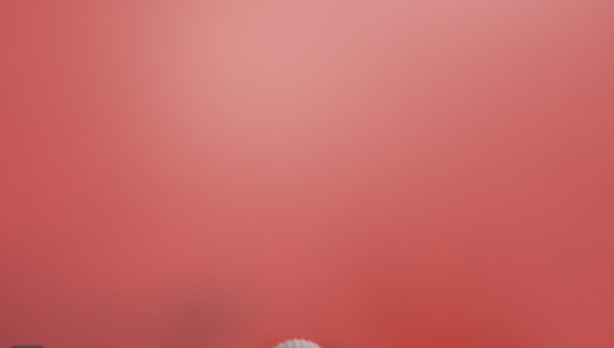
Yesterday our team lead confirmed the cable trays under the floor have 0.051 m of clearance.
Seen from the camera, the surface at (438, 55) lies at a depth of 0.219 m.
